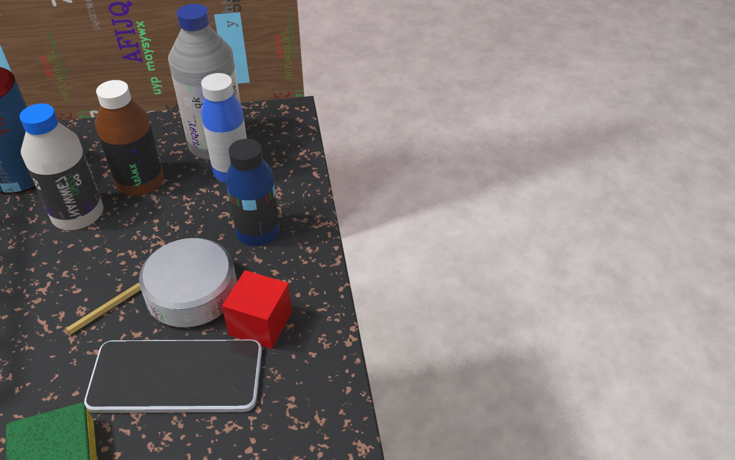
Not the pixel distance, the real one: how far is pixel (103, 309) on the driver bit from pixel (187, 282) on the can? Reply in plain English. About 86 mm.
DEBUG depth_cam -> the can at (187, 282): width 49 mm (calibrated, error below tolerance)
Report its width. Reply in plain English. You said it's 49 mm.
